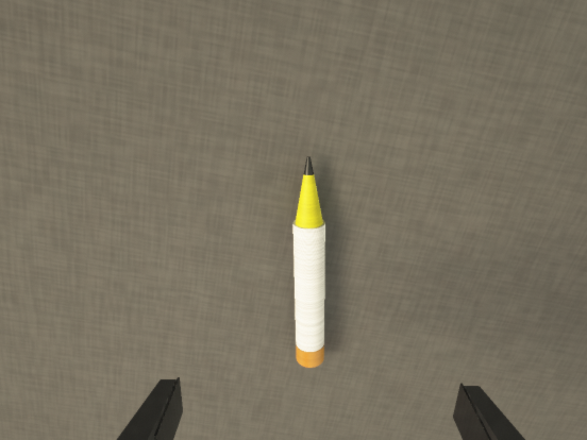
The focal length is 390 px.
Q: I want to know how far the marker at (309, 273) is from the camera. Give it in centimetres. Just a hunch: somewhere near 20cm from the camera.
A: 21.6
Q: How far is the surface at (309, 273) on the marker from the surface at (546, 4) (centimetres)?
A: 17.5
